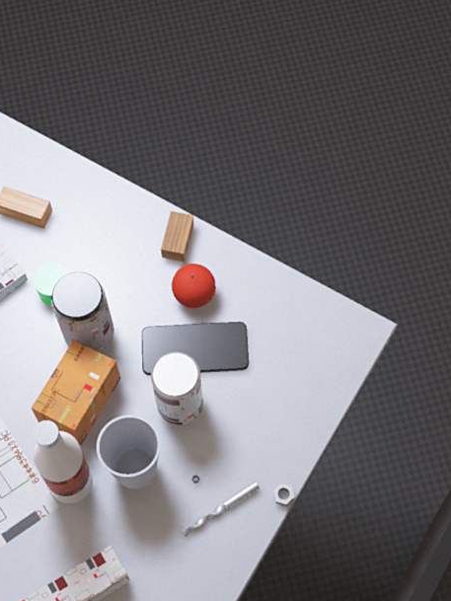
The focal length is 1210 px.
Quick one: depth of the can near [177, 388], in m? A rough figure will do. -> 1.6 meters
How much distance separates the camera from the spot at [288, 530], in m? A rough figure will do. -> 2.5 meters
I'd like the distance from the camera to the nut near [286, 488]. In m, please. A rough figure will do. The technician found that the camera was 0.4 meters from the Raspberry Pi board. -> 1.7 meters
